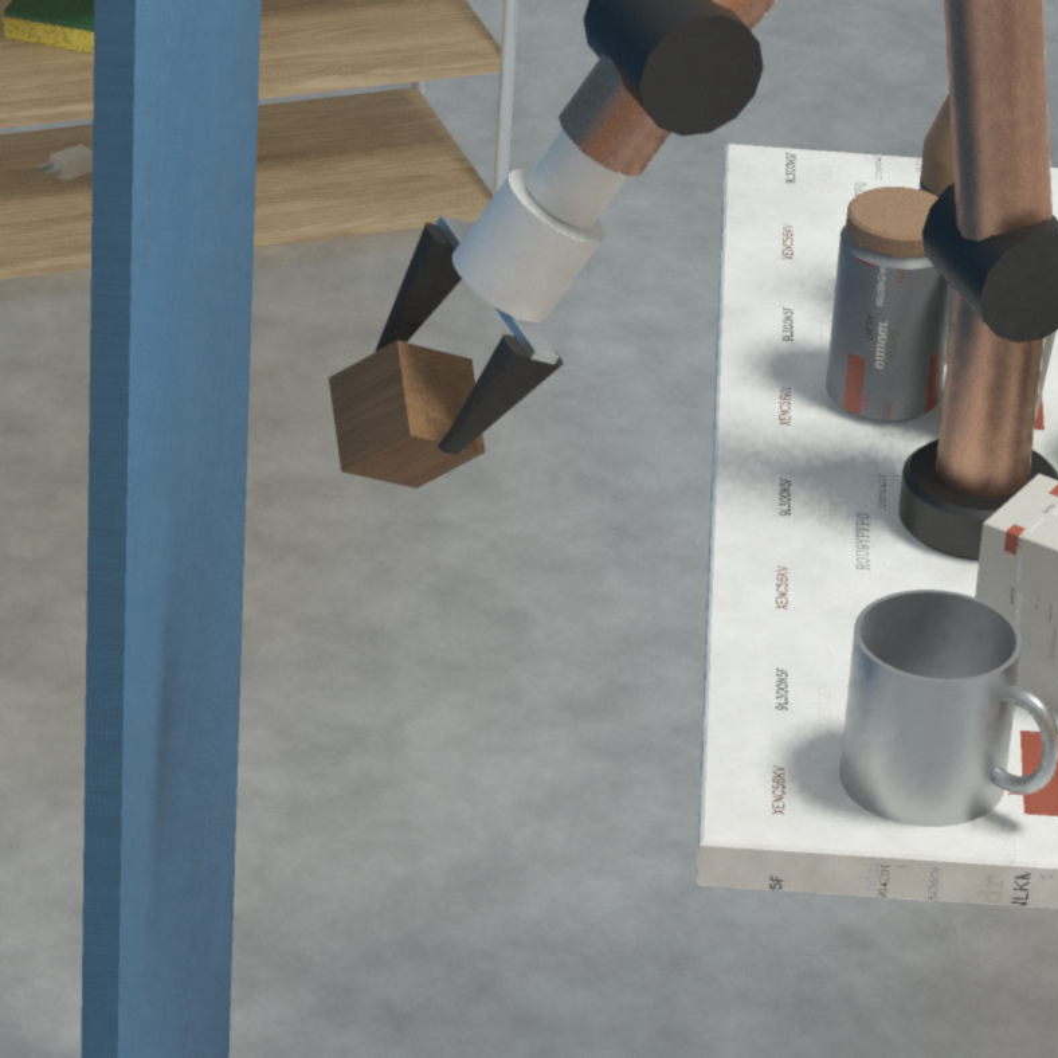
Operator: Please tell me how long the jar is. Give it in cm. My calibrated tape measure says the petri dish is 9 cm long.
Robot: Around 14 cm.
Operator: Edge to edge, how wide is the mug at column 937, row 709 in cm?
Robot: Around 11 cm.
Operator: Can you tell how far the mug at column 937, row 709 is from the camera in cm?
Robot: Around 300 cm.
